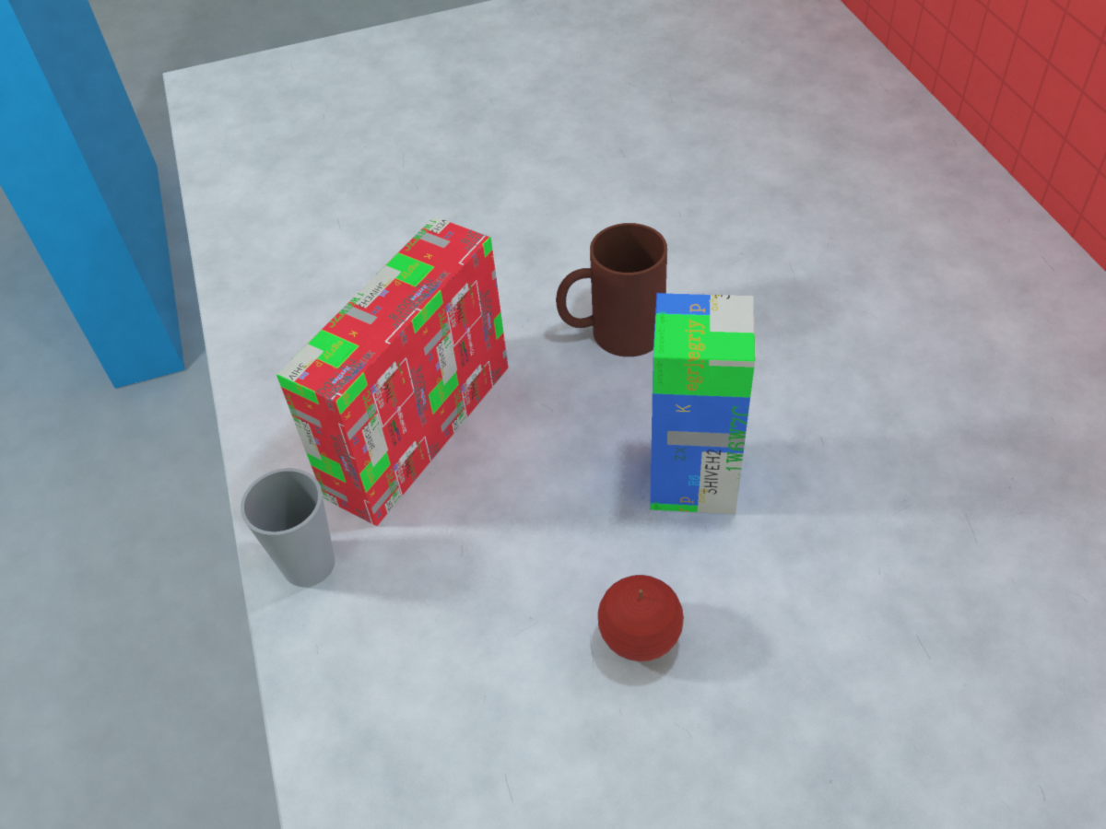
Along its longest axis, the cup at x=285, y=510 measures 10.3 cm.
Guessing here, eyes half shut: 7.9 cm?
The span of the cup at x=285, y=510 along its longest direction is 10.3 cm.
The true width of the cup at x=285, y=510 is 5.9 cm.
